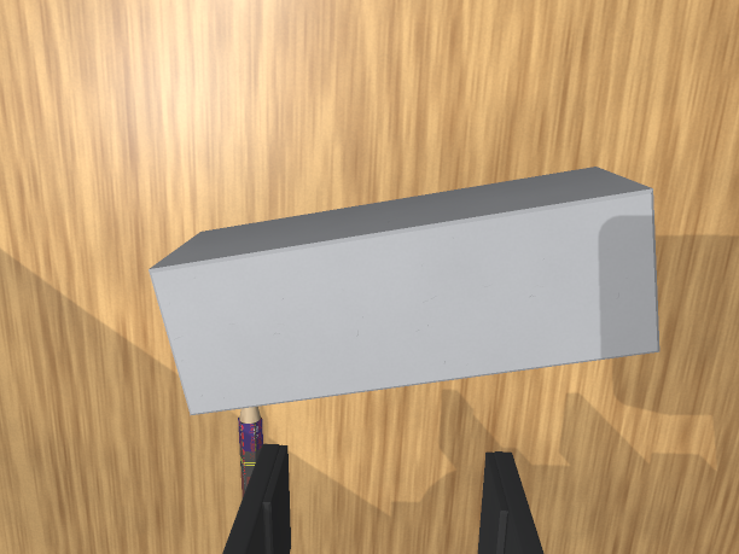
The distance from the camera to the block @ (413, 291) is 164 mm.
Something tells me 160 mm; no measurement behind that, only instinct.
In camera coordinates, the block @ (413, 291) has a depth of 164 mm.
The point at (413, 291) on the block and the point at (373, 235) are 19 mm apart.
